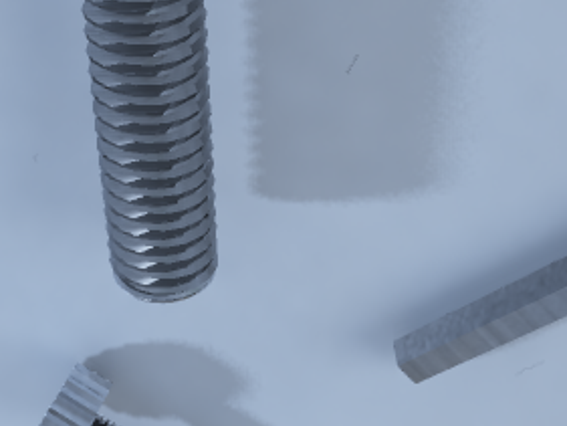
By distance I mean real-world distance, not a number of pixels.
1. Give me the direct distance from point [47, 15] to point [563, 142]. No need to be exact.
~3 inches
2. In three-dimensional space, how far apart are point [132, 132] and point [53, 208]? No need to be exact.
~2 inches
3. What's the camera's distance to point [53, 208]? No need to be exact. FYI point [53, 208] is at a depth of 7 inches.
7 inches
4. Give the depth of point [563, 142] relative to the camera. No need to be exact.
~6 inches
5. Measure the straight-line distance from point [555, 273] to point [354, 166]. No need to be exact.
~1 inch
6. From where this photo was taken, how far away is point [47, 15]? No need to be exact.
~6 inches
